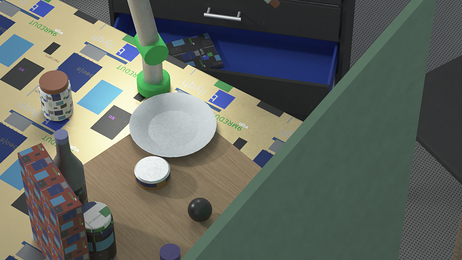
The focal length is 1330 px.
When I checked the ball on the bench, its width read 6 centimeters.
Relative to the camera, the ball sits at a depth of 328 centimeters.
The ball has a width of 6 centimeters.
